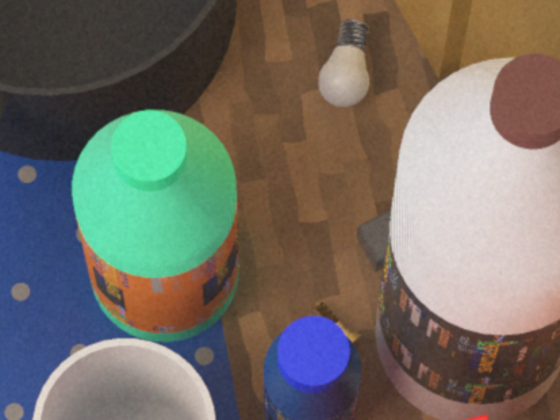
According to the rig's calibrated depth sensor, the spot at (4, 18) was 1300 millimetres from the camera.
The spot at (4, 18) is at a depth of 1300 millimetres.
